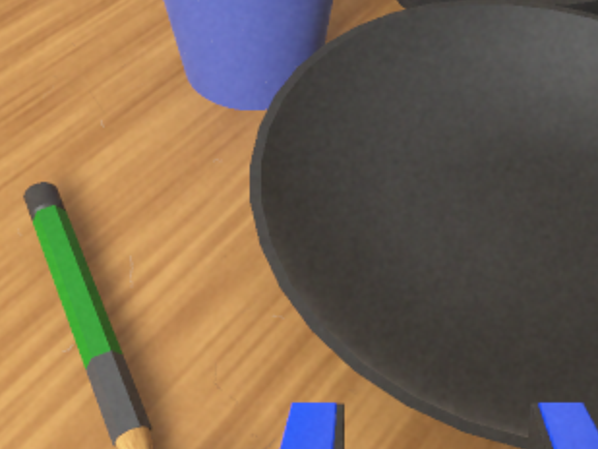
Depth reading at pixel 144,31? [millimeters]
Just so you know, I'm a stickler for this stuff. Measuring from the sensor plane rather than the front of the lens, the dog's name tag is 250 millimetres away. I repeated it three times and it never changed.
311 millimetres
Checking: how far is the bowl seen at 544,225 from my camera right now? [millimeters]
248 millimetres
